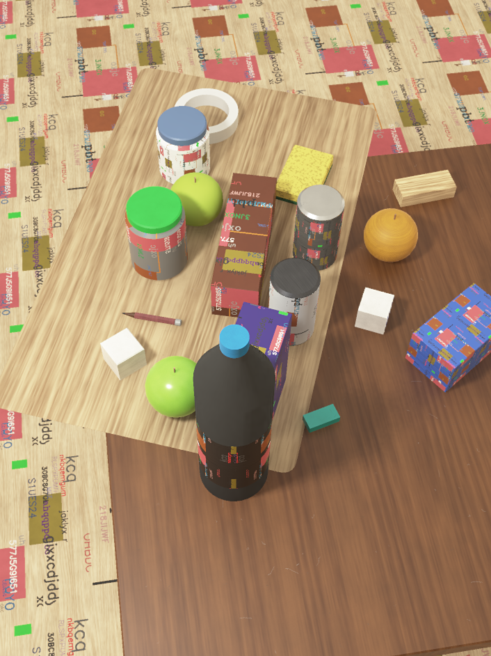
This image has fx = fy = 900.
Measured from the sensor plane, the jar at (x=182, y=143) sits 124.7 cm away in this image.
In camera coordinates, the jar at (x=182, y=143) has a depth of 124.7 cm.
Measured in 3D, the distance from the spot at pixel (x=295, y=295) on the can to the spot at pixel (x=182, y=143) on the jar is 31.2 cm.
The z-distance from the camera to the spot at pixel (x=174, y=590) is 99.3 cm.
